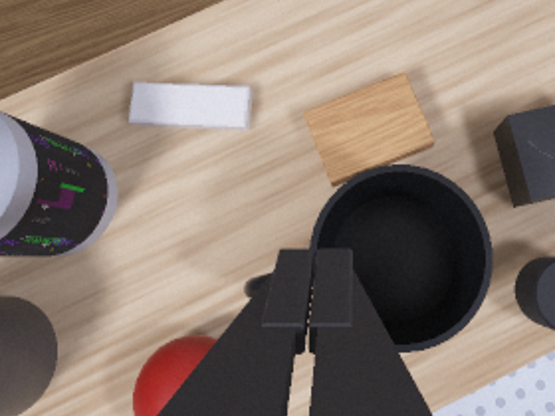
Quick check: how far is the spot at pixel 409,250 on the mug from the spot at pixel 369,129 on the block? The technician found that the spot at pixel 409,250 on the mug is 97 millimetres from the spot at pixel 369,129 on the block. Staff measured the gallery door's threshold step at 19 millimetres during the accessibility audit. 97 millimetres
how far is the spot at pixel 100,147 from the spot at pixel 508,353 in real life ~356 millimetres
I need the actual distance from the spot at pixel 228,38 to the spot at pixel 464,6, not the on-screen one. ~199 millimetres
